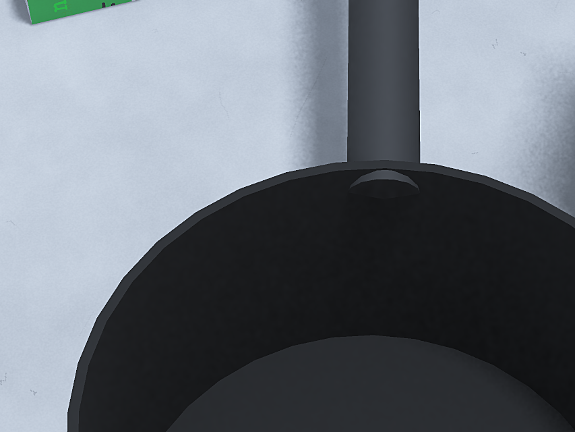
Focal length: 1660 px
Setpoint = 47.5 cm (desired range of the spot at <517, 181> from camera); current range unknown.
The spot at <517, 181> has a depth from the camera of 59.9 cm.
